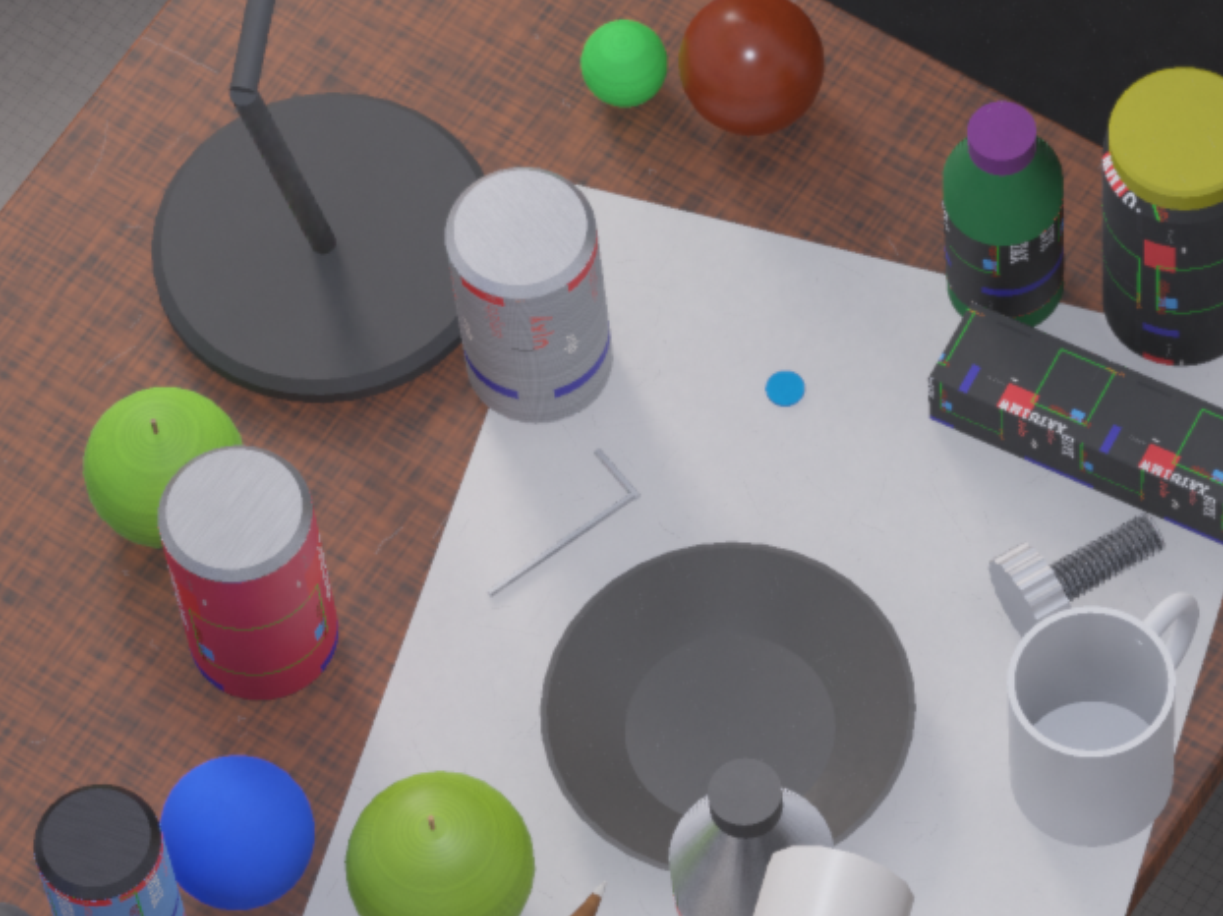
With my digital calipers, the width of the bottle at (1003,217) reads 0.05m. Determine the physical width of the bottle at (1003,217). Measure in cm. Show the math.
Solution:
Physical size ≈ 5.0 cm (given)
No estimate is needed, so the answer is 5.0 cm.
